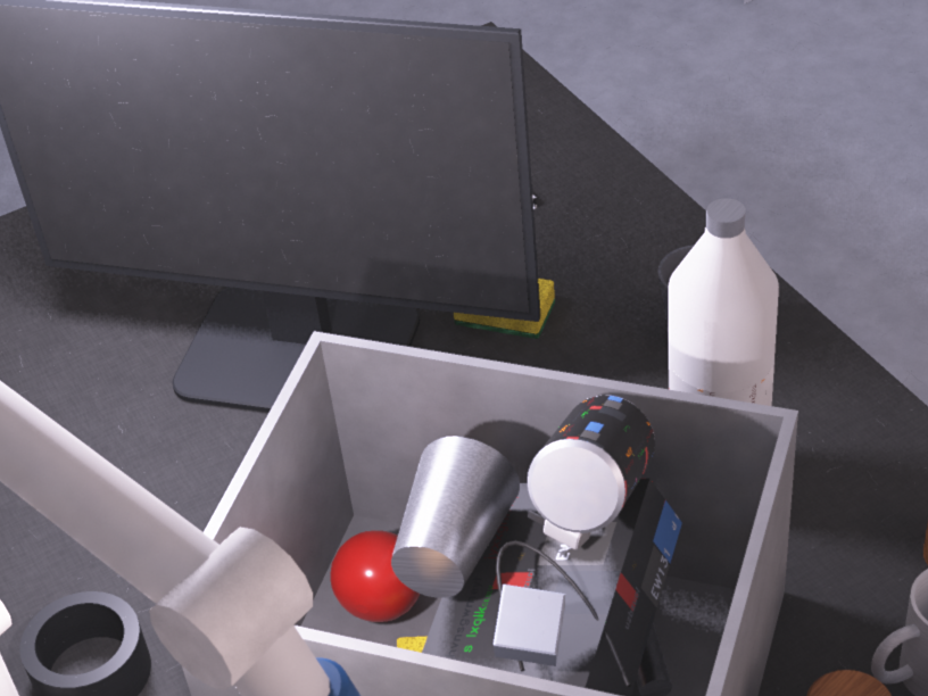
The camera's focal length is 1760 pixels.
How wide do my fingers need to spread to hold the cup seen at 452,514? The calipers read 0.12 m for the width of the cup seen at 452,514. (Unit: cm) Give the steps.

True size = 12.0 cm, as given
No estimate is needed, so the answer is 12.0 cm.
